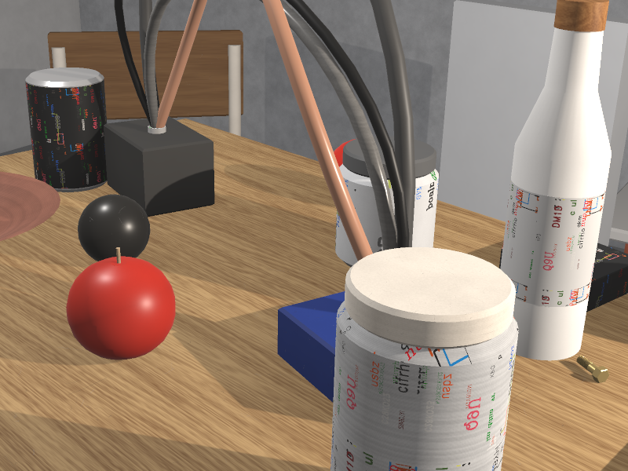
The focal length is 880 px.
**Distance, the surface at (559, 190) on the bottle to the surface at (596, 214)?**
about 1.4 in

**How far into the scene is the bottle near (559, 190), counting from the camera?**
about 21.4 in

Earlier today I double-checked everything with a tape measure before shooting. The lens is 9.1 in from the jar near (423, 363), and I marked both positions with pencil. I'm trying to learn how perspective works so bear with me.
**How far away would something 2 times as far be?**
18.2 in

